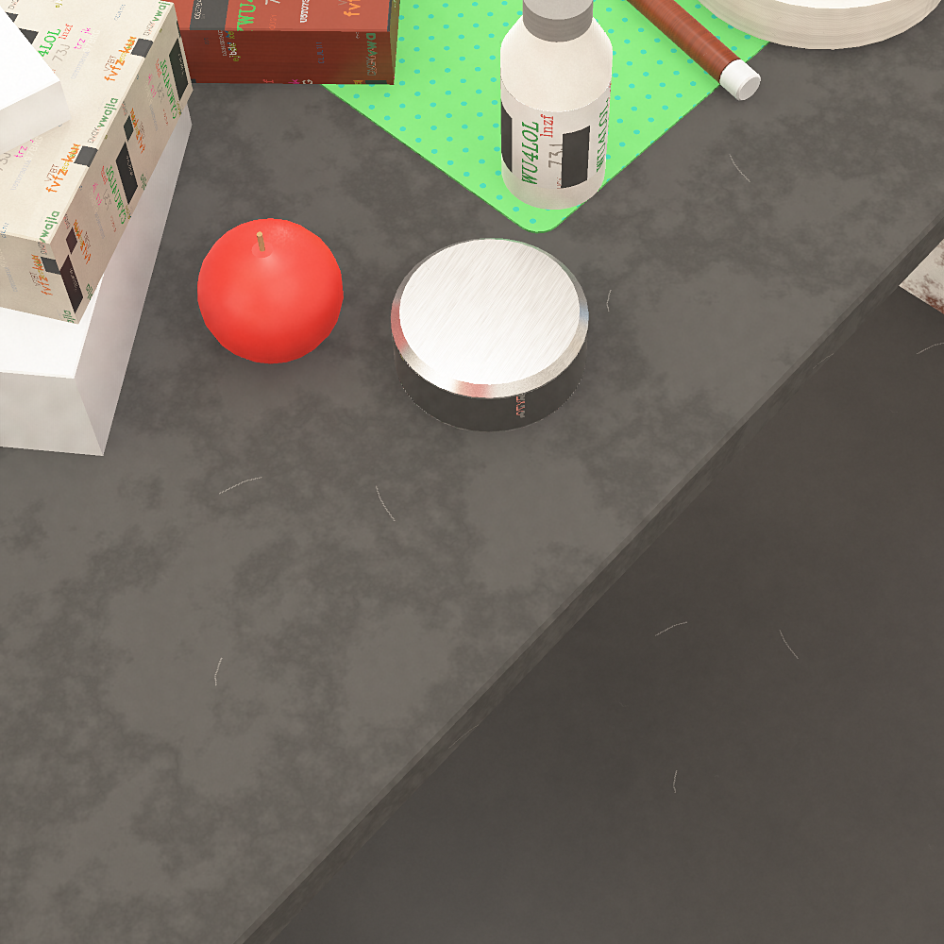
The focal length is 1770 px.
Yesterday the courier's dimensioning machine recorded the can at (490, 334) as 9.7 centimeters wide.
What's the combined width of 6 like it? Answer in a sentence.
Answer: Going by the figure you gave, it's 58.2 centimeters.
